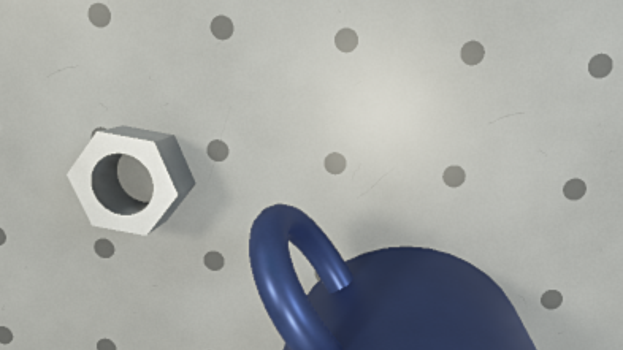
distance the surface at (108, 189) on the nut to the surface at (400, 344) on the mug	12 cm
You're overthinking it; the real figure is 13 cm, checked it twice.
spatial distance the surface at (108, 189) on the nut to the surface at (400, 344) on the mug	13 cm
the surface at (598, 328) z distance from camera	20 cm
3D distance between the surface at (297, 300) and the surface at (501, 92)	11 cm
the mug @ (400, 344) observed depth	13 cm
